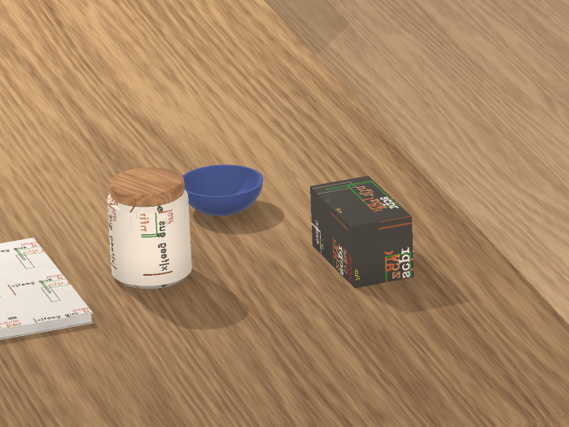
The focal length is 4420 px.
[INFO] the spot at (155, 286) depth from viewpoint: 15.8 feet.
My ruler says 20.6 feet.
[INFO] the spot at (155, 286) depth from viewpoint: 20.6 feet.
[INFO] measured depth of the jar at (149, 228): 20.5 feet.
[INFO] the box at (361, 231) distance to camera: 20.4 feet.
